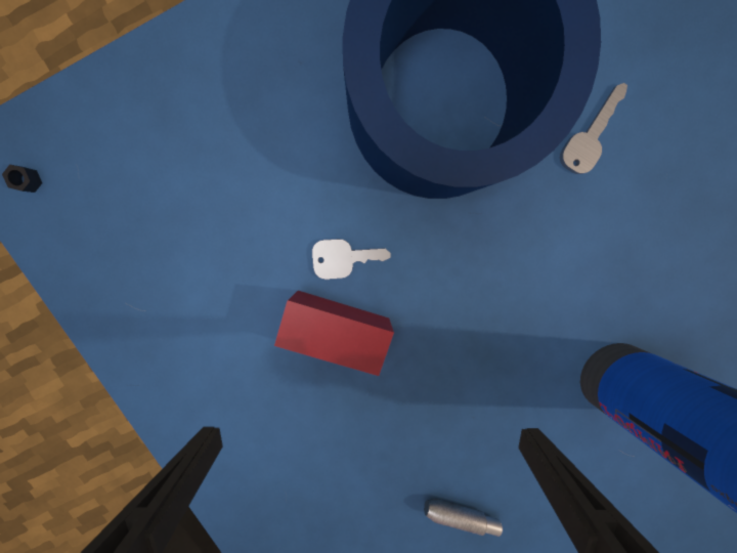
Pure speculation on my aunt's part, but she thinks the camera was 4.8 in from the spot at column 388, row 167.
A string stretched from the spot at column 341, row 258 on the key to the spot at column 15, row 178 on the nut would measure 7.4 in.
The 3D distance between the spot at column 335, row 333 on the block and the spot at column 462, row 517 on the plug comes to 6.3 in.
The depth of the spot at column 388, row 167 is 5.5 in.
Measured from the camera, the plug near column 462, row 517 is 7.7 in away.
